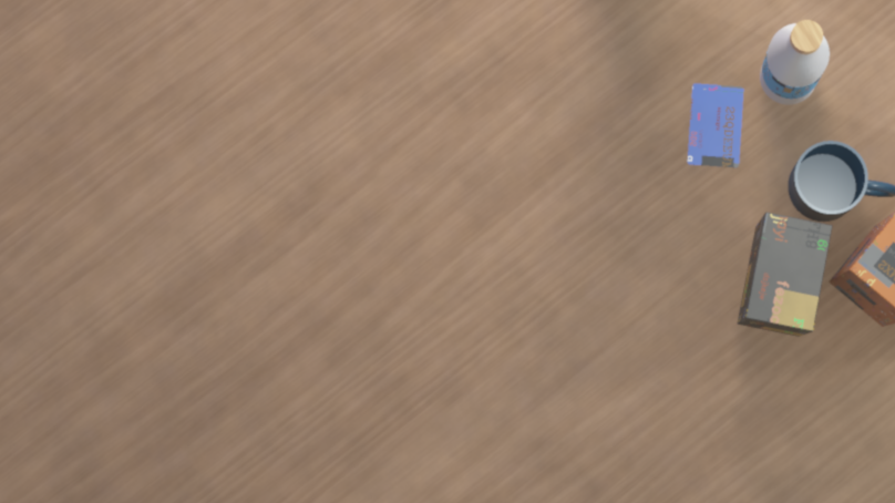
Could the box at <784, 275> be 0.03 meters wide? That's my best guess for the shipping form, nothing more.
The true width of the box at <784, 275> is 0.07 meters.
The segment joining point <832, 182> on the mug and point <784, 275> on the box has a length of 0.2 meters.
